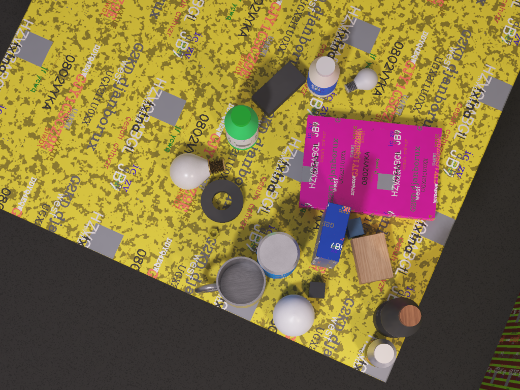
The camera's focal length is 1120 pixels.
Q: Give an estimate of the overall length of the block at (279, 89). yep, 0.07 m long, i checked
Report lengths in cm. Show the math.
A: Real size: about 7.0 cm (as stated)
So the length is 7.0 cm.
